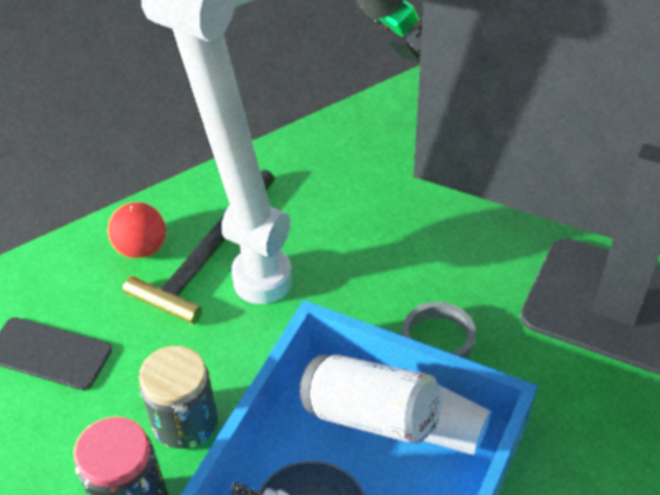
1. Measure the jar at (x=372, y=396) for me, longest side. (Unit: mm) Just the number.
158
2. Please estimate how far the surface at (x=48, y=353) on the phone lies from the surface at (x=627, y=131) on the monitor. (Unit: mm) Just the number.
754
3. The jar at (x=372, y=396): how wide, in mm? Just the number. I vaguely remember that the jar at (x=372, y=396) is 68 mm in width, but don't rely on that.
73
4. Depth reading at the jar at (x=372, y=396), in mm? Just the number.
1047
